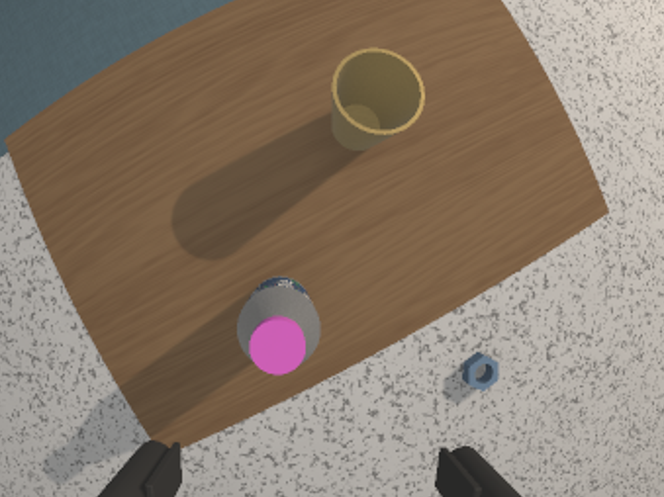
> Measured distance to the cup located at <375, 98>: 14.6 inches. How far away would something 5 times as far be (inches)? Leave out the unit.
73
